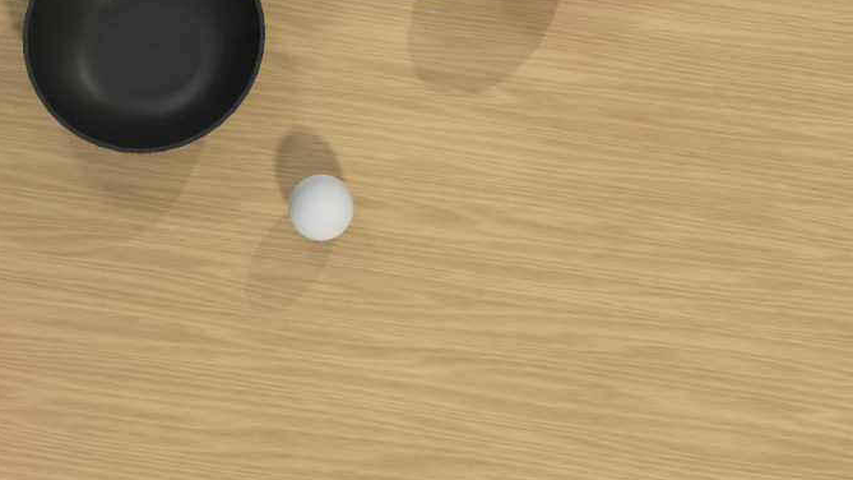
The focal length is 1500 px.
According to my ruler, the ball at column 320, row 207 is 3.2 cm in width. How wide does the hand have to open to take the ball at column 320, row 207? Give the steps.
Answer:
Real span ≈ 3.2 cm (as stated)
So the width is 3.2 cm.
